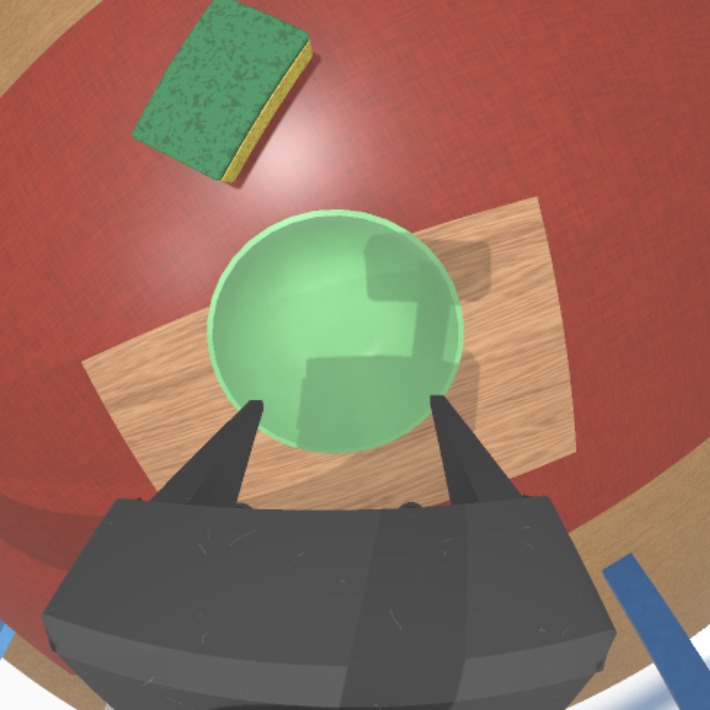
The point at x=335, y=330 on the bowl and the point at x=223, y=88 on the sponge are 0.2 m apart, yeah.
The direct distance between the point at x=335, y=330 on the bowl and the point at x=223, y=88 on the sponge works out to 0.2 m.
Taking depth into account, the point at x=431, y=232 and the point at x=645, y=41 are 0.293 m apart.
